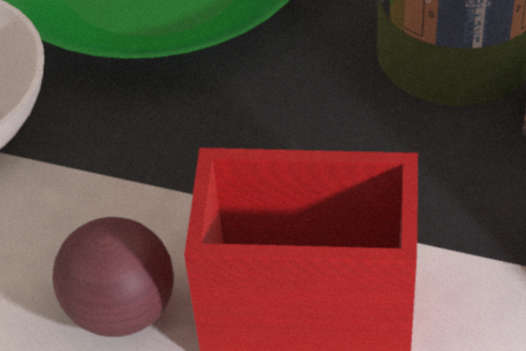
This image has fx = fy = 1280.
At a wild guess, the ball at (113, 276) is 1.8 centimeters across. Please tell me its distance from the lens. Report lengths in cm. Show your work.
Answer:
Physical size: about 5.3 cm
Opposite edges: (52, 277), (174, 277)
Size in the image = 174 - 52 = 122 px
Depth = focal length * physical size / size in the image = 1280 * 5.3 / 122 = 55.6 cm
